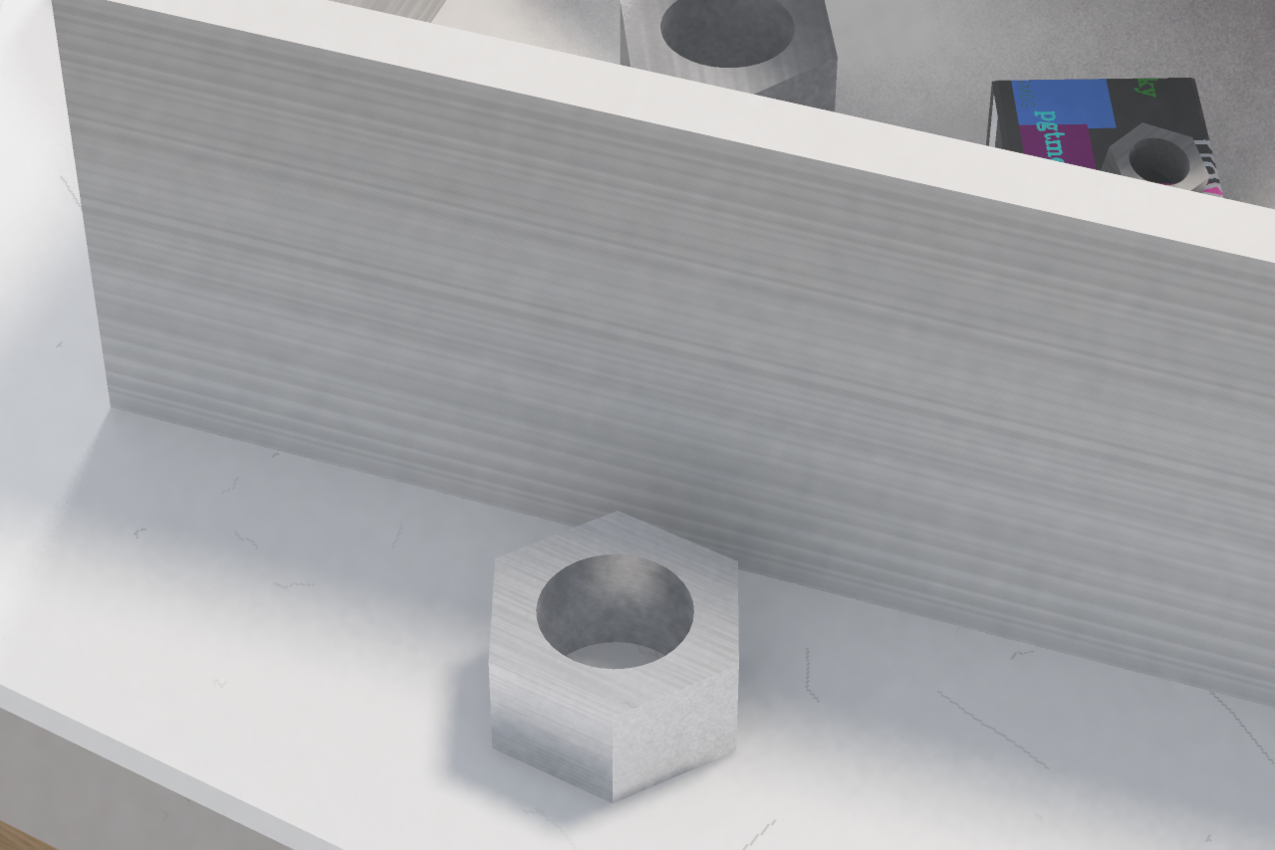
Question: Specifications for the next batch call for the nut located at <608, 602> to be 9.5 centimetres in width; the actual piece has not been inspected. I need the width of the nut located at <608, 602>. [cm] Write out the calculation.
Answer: Distance from the camera ≈ 42.9 cm
Edge pixels: (489, 656), (738, 656)
Size in the image = 738 - 489 = 249 px
Focal length ≈ 3350 px
True size = distance from the camera × size in the image / focal length = 42.9 × 249 / 3350 = 3.2 cm
